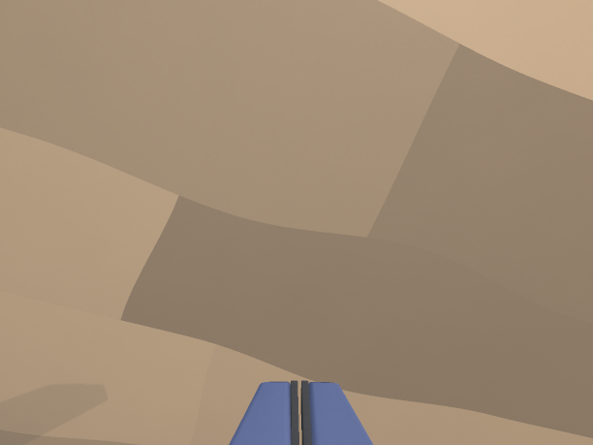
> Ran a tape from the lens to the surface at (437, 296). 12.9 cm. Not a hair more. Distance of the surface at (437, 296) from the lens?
The z-distance from the camera to the surface at (437, 296) is 12.9 cm.
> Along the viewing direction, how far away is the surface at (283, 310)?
Seen from the camera, the surface at (283, 310) lies at a depth of 12.9 cm.
